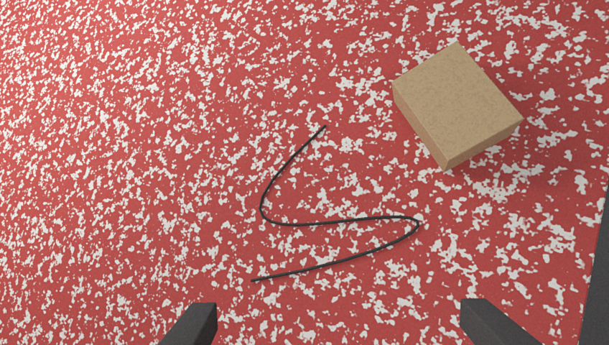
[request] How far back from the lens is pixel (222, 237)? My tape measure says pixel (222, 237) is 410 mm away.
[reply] 410 mm.
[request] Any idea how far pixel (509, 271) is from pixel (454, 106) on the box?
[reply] Around 165 mm.
